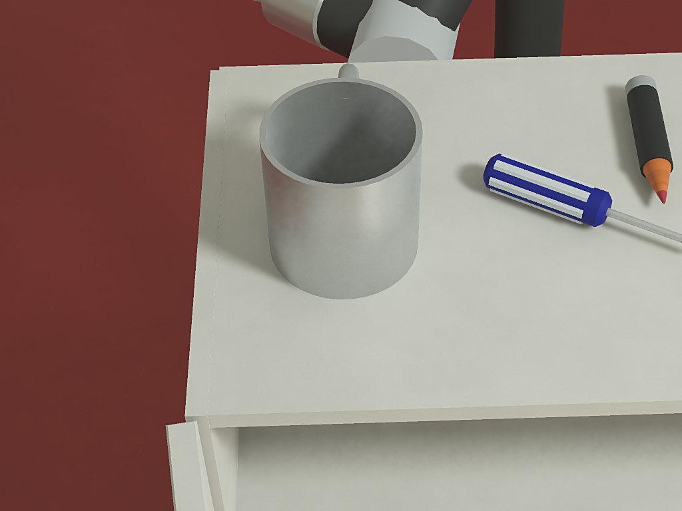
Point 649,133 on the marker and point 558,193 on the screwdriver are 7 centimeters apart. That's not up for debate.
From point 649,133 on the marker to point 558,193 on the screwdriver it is 7 centimeters.
